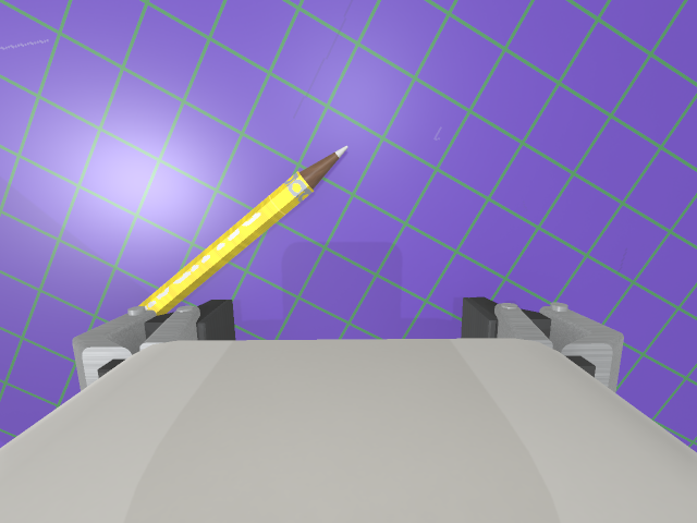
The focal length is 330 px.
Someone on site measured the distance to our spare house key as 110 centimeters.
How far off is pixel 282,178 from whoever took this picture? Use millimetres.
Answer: The depth is 122 millimetres.
